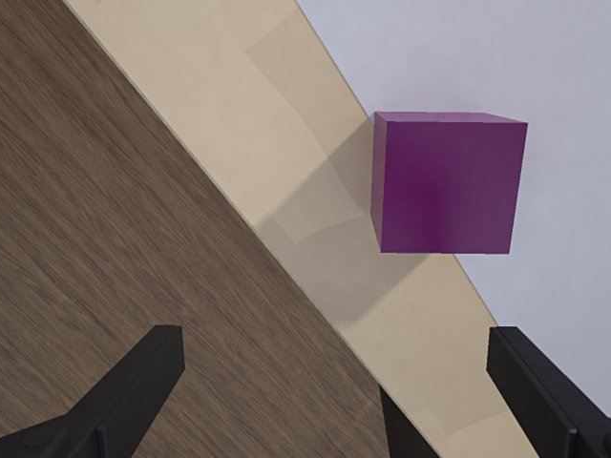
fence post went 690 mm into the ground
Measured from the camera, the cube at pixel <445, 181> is 146 mm away.
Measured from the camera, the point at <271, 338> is 968 mm away.
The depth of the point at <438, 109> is 181 mm.
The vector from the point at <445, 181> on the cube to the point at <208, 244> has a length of 799 mm.
